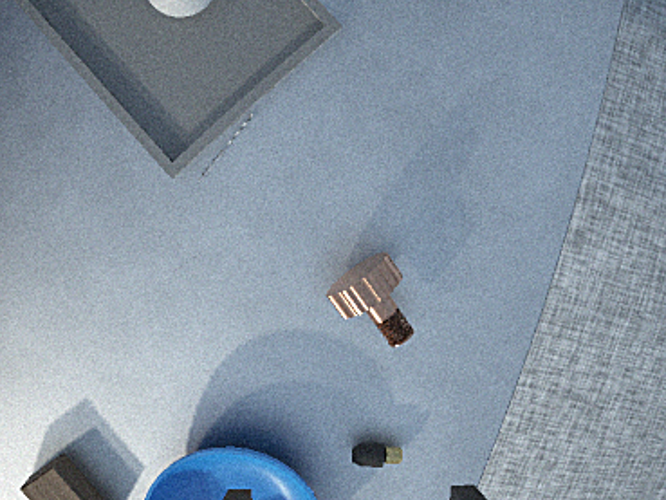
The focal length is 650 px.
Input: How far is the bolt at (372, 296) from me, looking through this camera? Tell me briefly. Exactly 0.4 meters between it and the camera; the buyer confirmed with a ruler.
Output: Along the camera's viewing axis, the bolt at (372, 296) is 0.4 meters out.
